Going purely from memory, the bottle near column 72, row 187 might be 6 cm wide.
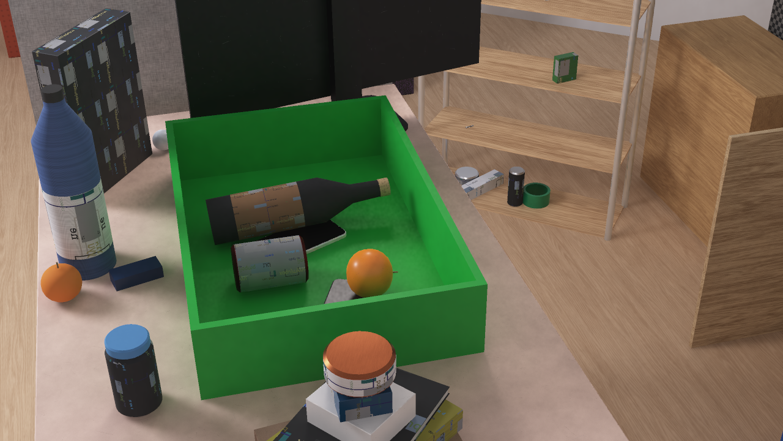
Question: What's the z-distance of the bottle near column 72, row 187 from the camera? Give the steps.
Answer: Actual span ≈ 8.6 cm
Edge pixels: (42, 187), (100, 176)
Span in the image = √((100 − 42)² + (187 − 176)²) = 59 px
Focal length ≈ 1020 px
Distance from the camera = focal length × actual span ÷ span in the image = 1020 × 8.6 ÷ 59 = 148.7 cm
